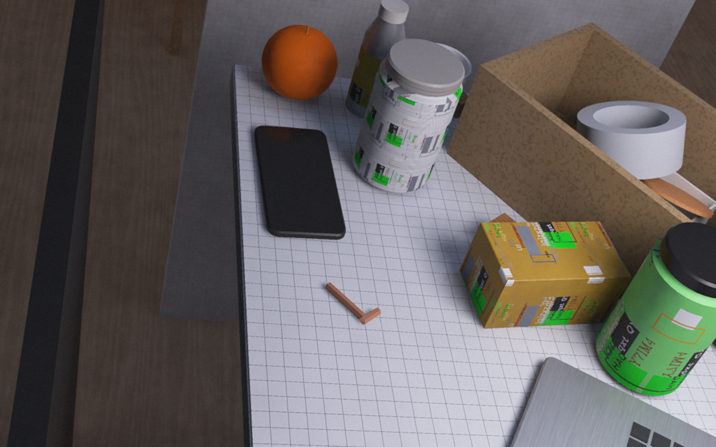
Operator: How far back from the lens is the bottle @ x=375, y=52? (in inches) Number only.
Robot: 41.7
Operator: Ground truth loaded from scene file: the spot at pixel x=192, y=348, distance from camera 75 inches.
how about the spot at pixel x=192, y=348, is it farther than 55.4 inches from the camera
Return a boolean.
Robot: True
